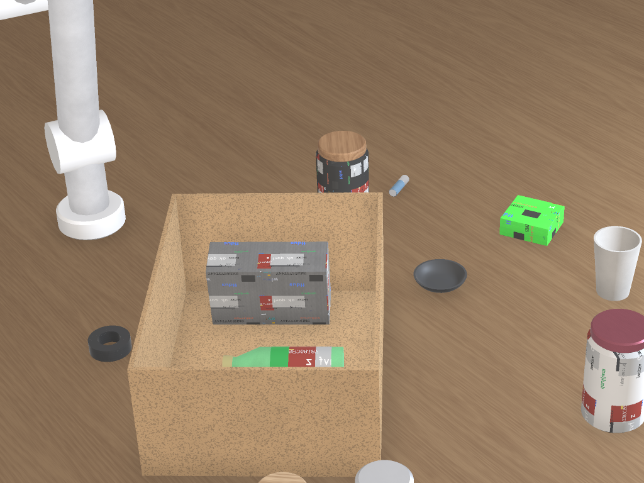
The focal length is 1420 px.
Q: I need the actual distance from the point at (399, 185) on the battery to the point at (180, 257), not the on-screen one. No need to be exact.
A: Roughly 0.4 m
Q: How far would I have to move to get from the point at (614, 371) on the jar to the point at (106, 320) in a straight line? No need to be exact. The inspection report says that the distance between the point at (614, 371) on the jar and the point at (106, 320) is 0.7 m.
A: 0.7 m
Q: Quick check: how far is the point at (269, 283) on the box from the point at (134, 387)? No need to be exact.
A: Roughly 0.3 m
